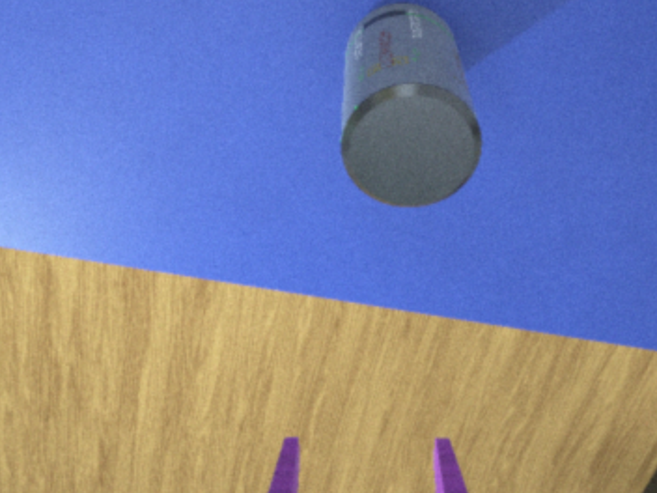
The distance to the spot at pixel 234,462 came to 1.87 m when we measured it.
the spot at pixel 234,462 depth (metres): 1.87
